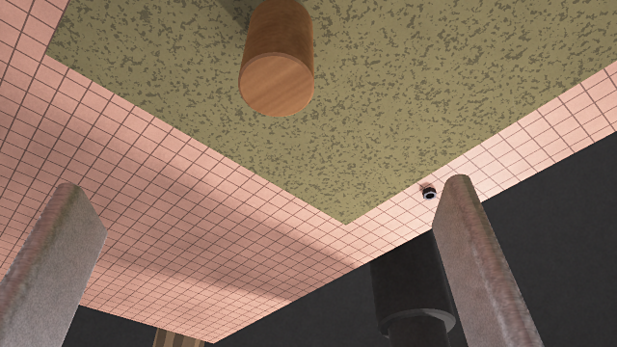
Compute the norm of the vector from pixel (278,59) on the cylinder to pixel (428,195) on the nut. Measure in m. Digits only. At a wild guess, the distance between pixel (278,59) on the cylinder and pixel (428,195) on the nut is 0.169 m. 0.198
